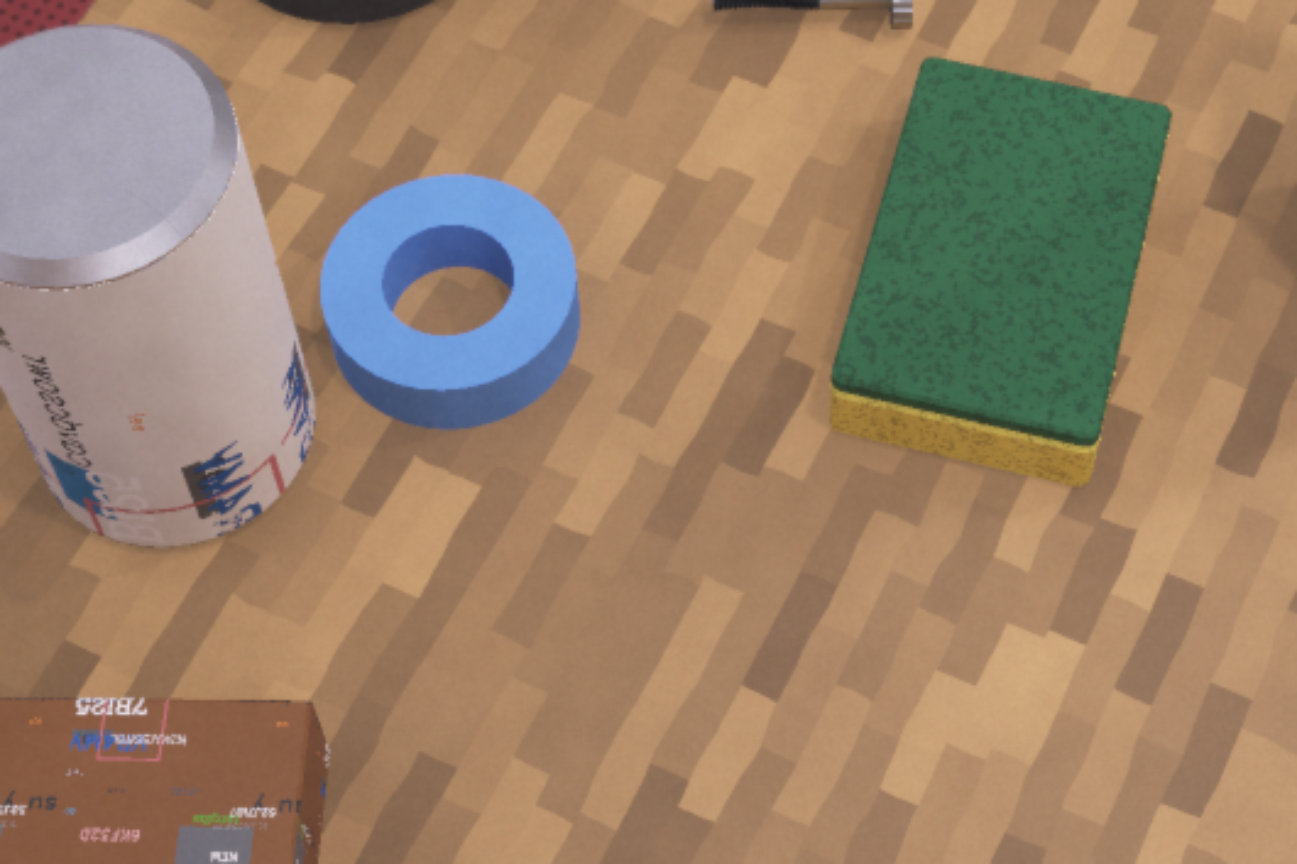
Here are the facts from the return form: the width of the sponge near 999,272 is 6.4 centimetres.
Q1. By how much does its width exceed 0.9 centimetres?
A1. 5.5 centimetres

